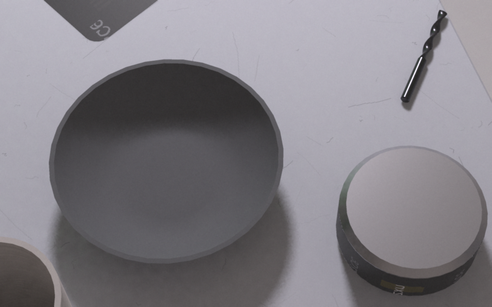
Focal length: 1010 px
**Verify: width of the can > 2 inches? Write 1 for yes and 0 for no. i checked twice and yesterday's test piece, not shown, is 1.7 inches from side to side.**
1

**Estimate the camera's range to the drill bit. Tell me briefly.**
Approximately 26 inches.

